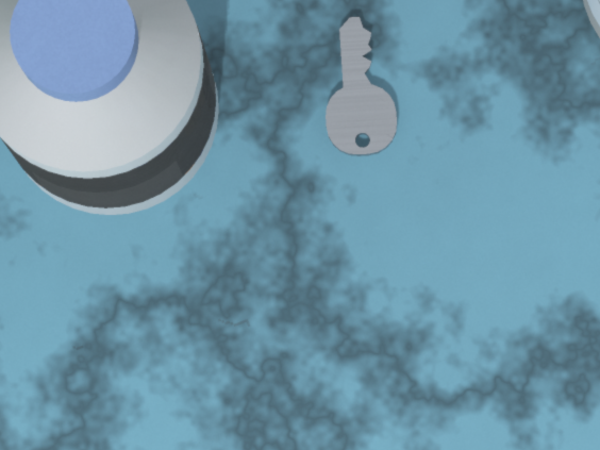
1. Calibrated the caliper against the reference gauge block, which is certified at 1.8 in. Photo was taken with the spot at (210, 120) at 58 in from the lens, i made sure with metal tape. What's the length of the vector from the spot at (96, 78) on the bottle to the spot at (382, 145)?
around 7 in
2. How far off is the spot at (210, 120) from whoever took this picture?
58 in
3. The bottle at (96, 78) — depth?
around 53.1 in
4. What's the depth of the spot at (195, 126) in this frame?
around 56.5 in
